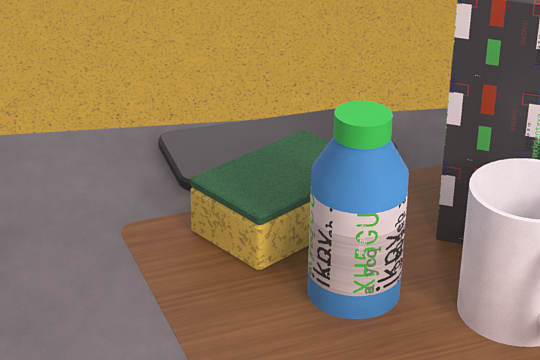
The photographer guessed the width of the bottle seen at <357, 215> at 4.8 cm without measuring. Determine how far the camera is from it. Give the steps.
Actual size ≈ 5.0 cm
Edge pixels: (310, 207), (406, 211)
Size in pixels = sqrt((406 - 310)^2 + (211 - 207)^2) = 96 px
Focal length ≈ 1240 px
Distance = focal length * actual size / size in pixels = 1240 * 5.0 / 96 = 64.6 cm
